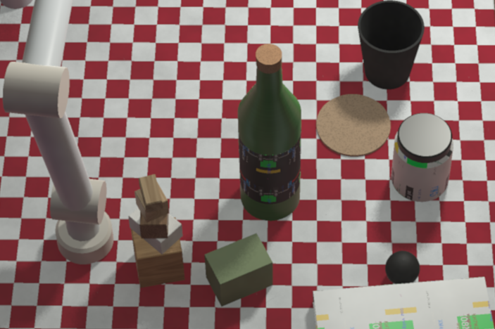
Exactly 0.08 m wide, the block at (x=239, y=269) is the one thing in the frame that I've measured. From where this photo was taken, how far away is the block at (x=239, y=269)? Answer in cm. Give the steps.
Physical span ≈ 8.0 cm (from the question)
Edge pixels: (209, 282), (269, 256)
Apparent span = √((269 − 209)² + (282 − 256)²) = 65 px
Focal length ≈ 1760 px
Distance = focal length × physical span / apparent span = 1760 × 8.0 / 65 = 216.6 cm
